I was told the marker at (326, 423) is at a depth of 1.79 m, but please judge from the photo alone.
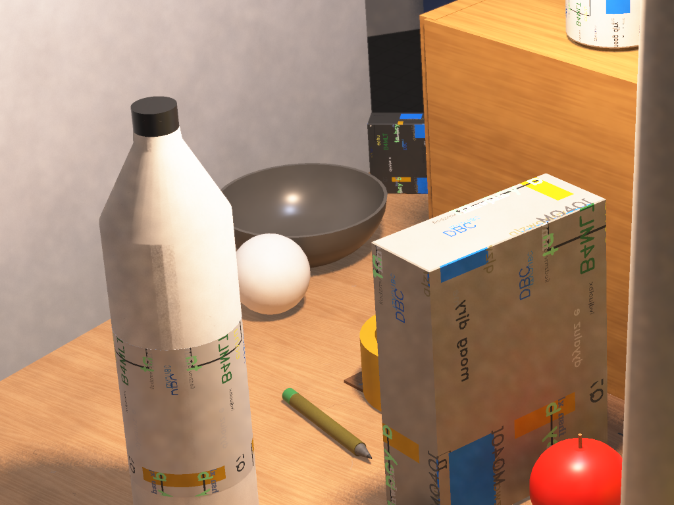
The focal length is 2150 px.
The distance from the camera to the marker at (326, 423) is 1.6 m.
